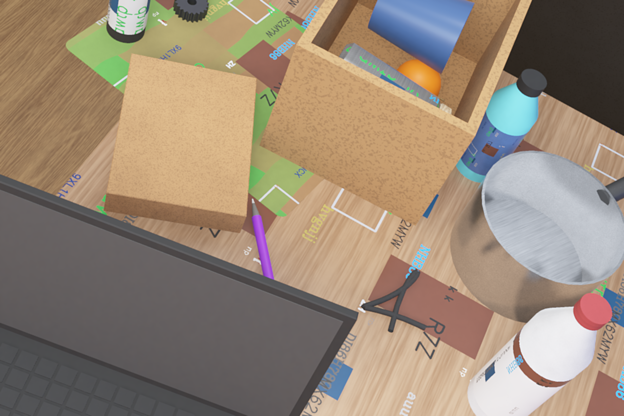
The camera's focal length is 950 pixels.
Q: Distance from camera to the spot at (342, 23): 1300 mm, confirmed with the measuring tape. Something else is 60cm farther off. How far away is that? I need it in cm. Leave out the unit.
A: 190
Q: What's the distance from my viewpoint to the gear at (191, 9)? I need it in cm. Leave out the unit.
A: 125.8
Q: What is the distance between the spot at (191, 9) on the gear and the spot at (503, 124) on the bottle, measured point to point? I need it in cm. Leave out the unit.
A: 43.7
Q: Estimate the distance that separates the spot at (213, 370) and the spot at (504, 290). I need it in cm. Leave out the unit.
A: 37.4
